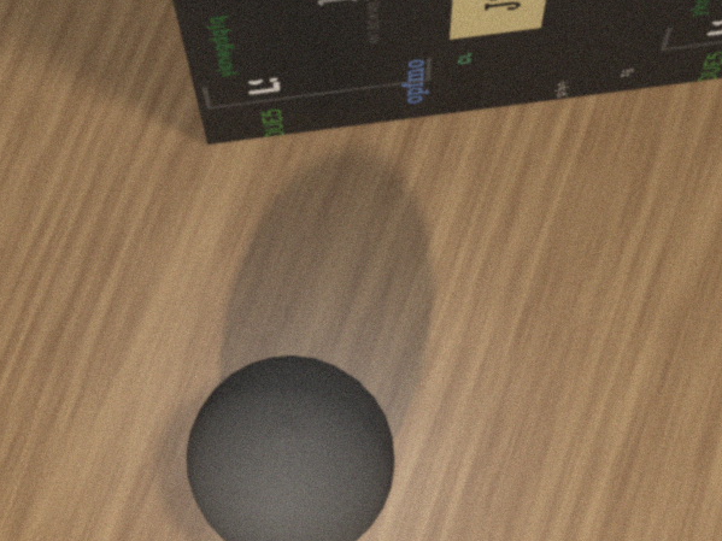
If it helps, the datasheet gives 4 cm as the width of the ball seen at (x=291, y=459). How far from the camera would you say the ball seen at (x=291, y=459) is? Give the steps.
Real span = 4.0 cm, as given
Endpoints: (217, 533), (363, 387)
Span in the image = √((363 − 217)² + (533 − 387)²) = 206 px
Focal length ≈ 1690 px
Depth = focal length × real span / span in the image = 1690 × 4.0 / 206 = 32.8 cm
